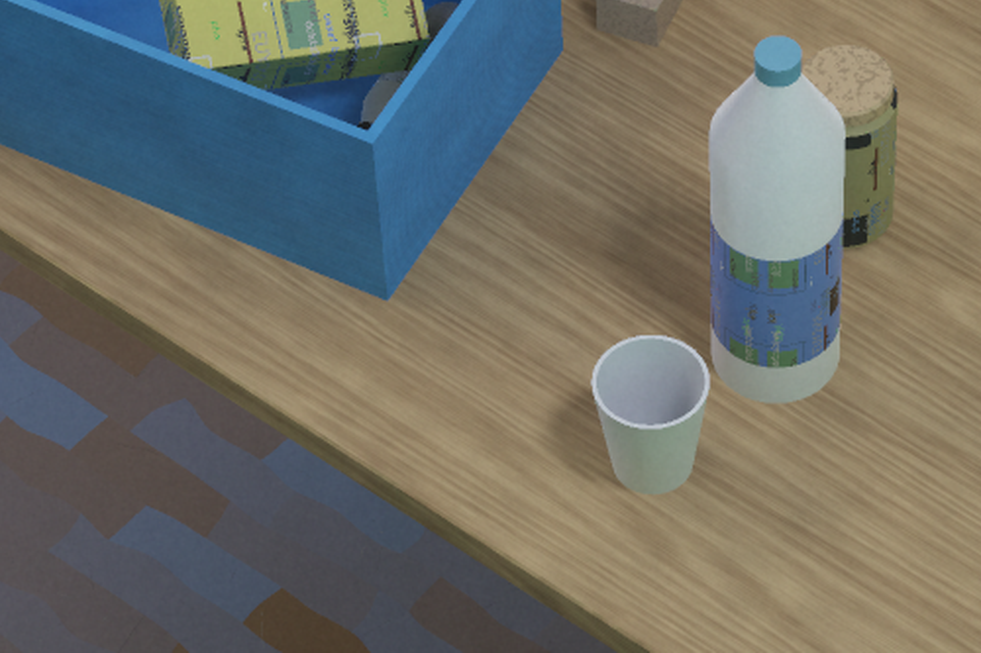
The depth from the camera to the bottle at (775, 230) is 9.8ft.
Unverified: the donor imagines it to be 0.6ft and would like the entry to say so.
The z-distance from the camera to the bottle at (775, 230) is 9.8ft.
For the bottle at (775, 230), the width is 0.3ft.
